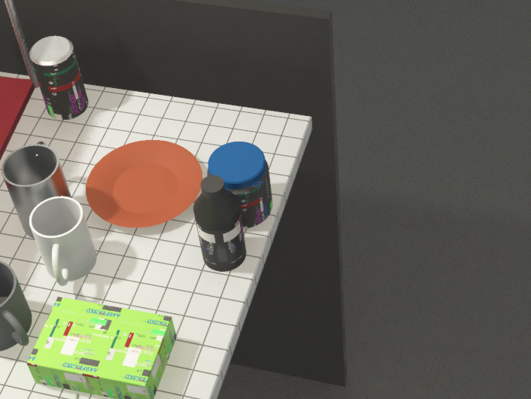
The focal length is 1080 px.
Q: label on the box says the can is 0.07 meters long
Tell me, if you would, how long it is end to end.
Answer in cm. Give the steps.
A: True size ≈ 7.0 cm, as given
There's nothing to calculate: the length is 7.0 cm.
